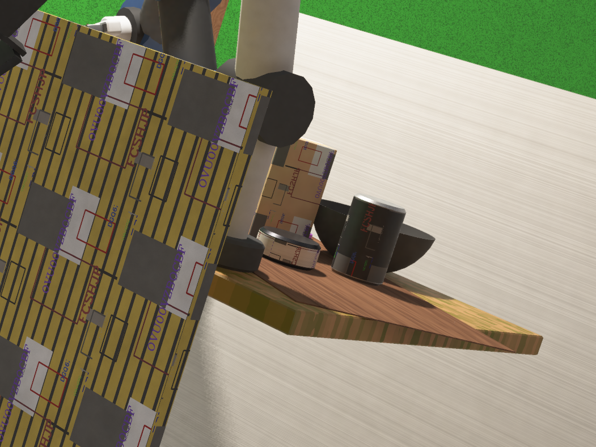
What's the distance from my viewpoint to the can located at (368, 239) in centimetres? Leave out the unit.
189

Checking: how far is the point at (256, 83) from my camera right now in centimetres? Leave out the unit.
163

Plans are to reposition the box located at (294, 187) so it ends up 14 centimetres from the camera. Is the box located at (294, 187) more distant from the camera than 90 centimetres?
Yes

